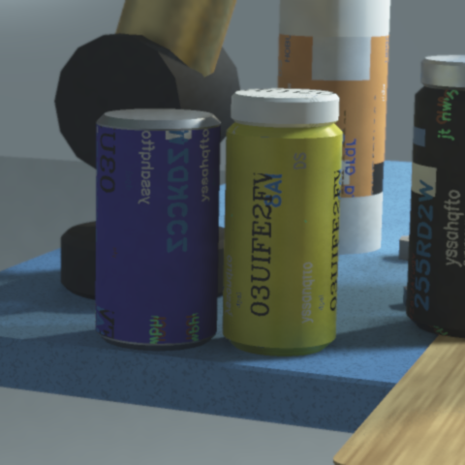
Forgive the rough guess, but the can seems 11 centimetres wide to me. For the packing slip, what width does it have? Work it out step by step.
Depth ≈ 83.9 cm
Endpoints: (96, 229), (218, 229)
Apparent size = 218 − 96 = 122 px
Focal length ≈ 1590 px
True size = depth × apparent size ÷ focal length = 83.9 × 122 ÷ 1590 = 6.4 cm
